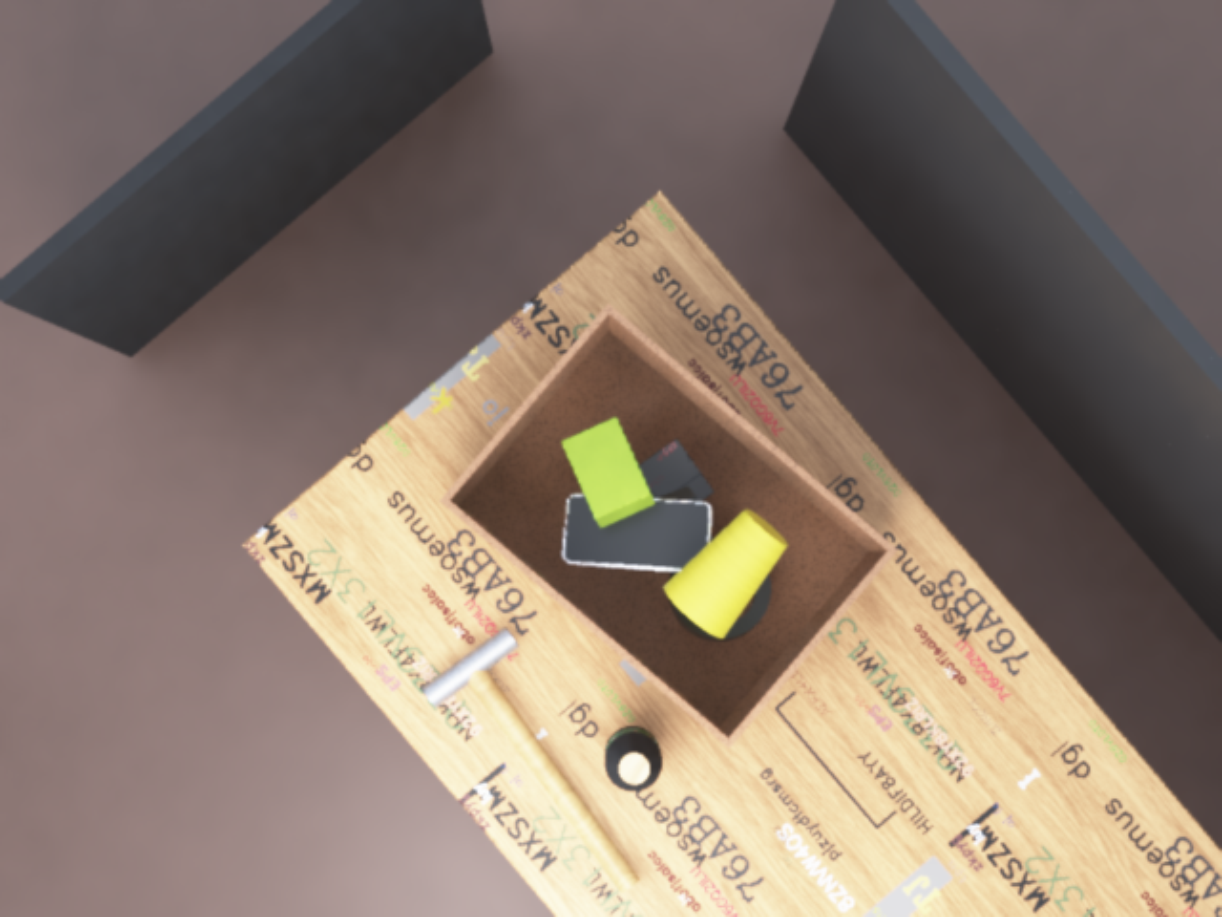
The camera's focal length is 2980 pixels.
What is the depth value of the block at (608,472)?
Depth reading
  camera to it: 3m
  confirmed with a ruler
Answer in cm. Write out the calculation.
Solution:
Depth ≈ 300.0 cm (from the question)
No estimate is needed, so the answer is 300.0 cm.
